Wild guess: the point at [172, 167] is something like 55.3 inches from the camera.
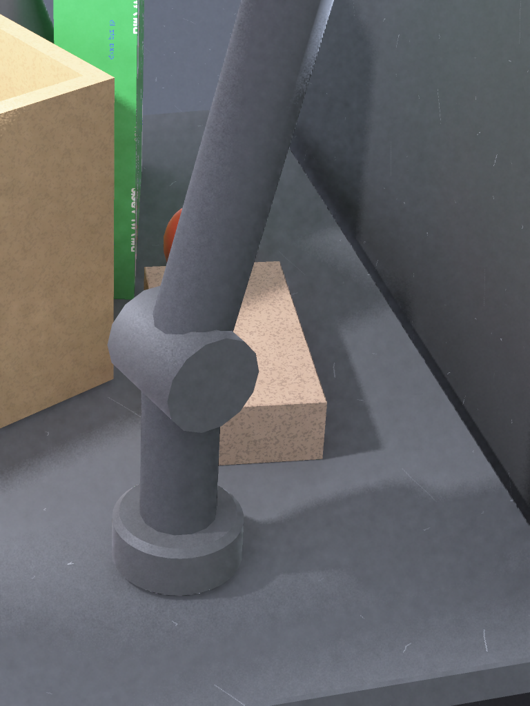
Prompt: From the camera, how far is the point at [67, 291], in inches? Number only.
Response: 45.6

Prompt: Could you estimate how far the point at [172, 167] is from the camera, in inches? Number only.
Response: 58.6

